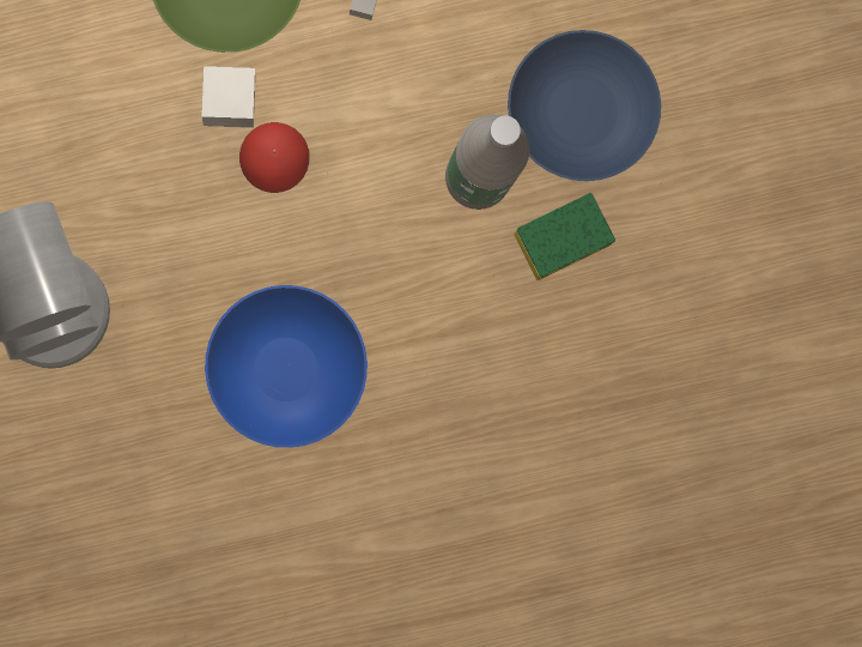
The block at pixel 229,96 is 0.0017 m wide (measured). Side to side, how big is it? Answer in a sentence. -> It looks closer to 0.06 m, so I'd double-check that 0.0017 m.
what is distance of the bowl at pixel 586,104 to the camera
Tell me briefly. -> Close to 2.51 m.
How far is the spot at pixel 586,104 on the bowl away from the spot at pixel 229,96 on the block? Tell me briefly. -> Close to 0.42 m.
